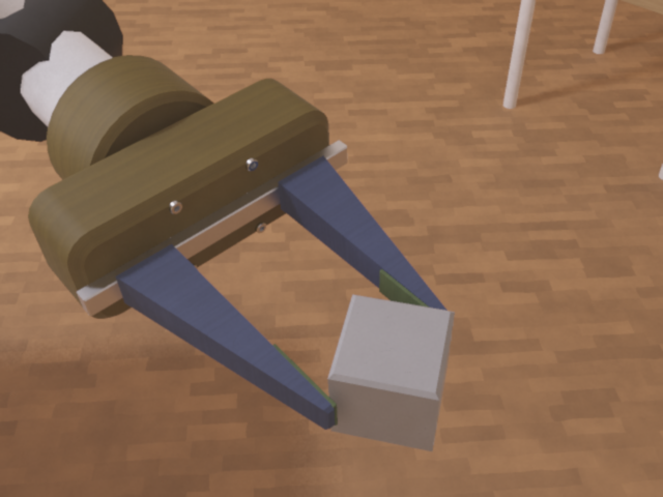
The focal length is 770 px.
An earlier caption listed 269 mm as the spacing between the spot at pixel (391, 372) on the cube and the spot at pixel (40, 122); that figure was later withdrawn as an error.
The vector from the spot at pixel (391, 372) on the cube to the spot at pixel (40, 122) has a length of 225 mm.
